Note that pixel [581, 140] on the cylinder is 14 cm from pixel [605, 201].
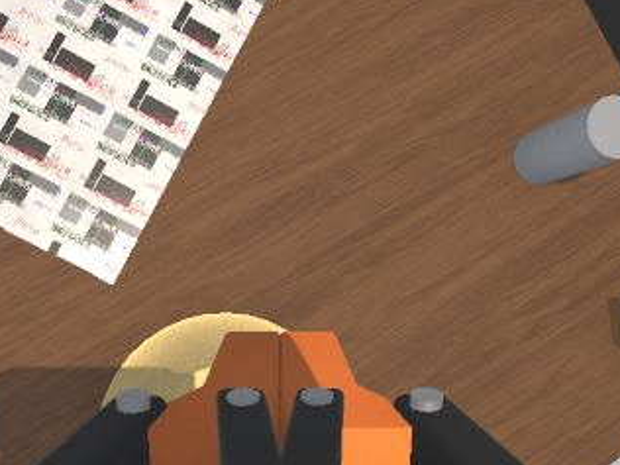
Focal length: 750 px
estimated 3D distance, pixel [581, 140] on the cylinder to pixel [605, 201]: 14 cm
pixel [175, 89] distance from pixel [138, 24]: 6 cm
